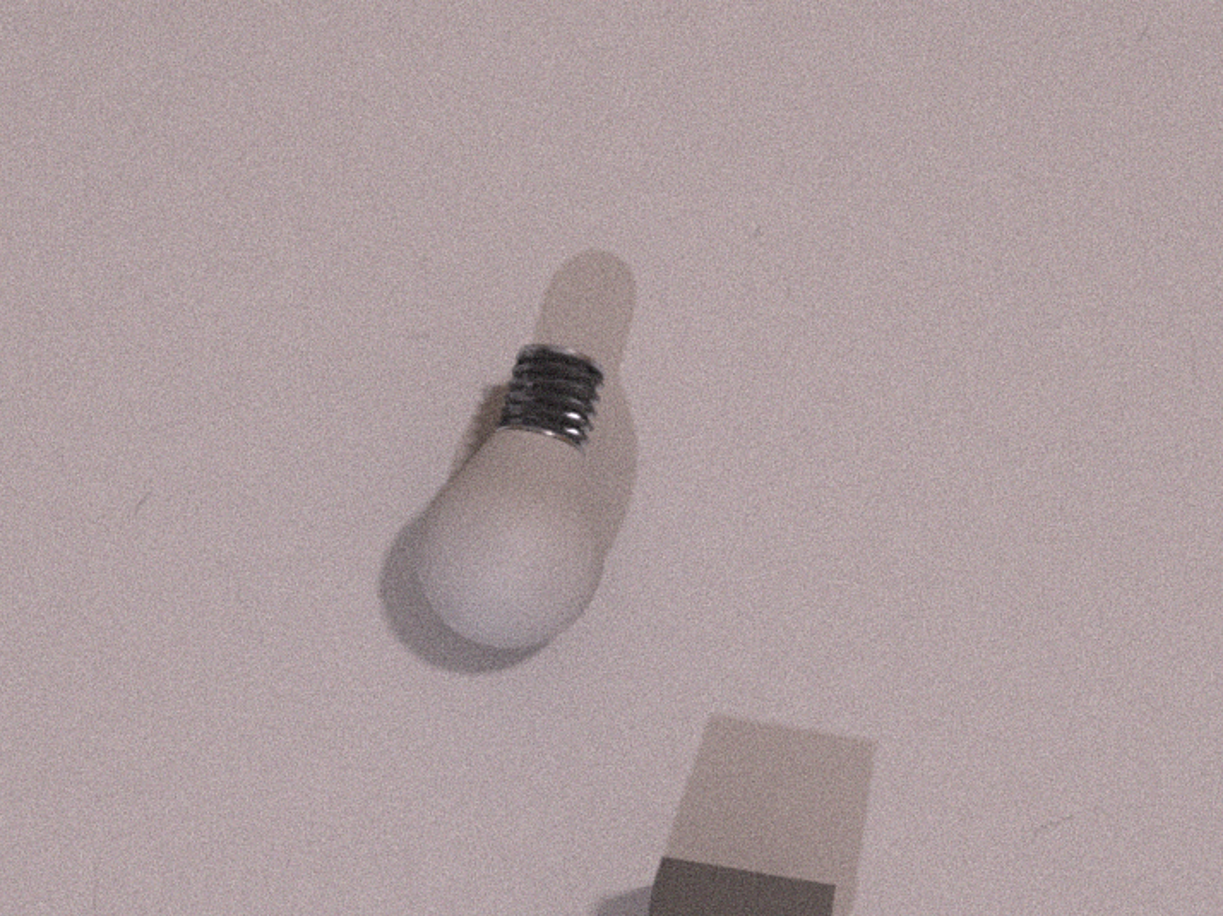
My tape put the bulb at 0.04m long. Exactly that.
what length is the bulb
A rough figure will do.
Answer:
The true length of the bulb, not its pixel size, is 0.04m.
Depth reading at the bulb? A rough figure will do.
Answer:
Seen from the camera, the bulb lies at a depth of 0.4m.
